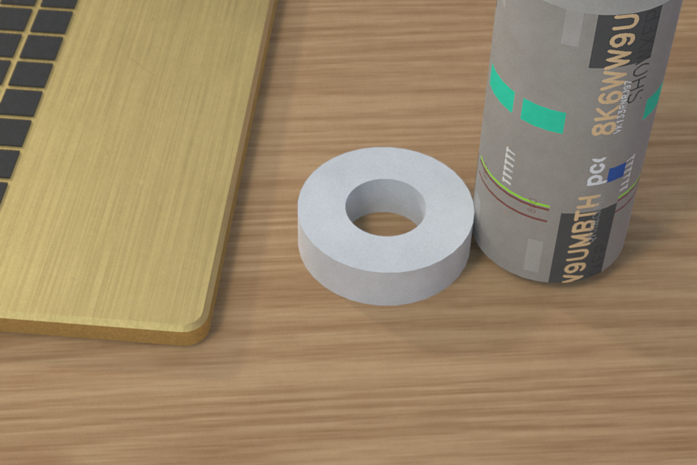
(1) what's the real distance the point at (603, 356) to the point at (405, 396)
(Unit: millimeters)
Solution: 77 mm or so.
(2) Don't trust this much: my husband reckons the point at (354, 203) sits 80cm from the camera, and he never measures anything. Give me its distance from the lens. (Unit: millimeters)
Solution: Approximately 536 mm.
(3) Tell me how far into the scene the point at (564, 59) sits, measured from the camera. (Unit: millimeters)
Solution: Roughly 437 mm.
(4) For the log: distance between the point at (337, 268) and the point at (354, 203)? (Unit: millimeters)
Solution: They're about 41 mm apart.
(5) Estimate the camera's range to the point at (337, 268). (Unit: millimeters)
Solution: Depth: 505 mm.
